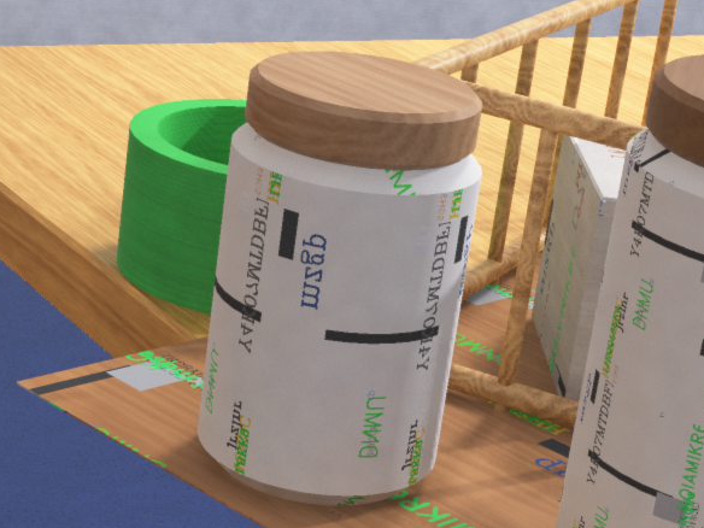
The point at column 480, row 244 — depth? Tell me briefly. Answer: Estimated at 0.794 meters.
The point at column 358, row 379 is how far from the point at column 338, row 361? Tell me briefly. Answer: Somewhere around 0.008 meters.
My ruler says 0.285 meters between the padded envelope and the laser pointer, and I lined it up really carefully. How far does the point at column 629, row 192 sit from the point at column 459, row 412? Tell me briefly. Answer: The distance is about 0.154 meters.
